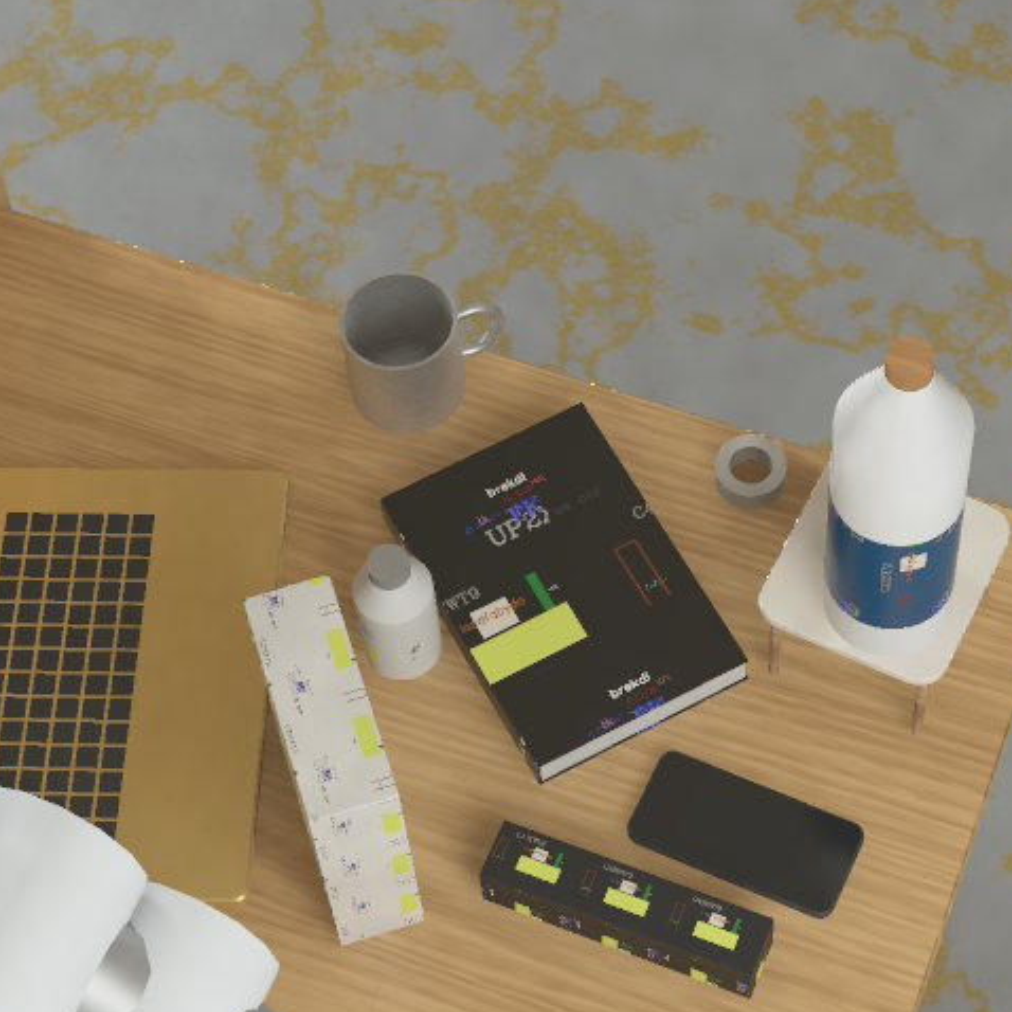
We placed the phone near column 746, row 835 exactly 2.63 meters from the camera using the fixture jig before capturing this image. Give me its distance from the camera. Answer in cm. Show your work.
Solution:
Distance = 263.0 cm, as given
There's nothing to calculate: the depth is 263.0 cm.
